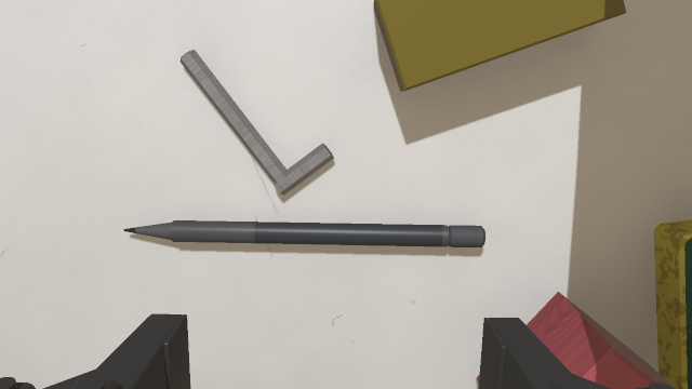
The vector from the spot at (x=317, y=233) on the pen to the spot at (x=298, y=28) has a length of 6.8 centimetres.
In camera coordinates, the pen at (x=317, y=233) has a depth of 17.4 centimetres.
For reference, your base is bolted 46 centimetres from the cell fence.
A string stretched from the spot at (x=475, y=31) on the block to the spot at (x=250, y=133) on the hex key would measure 7.7 centimetres.
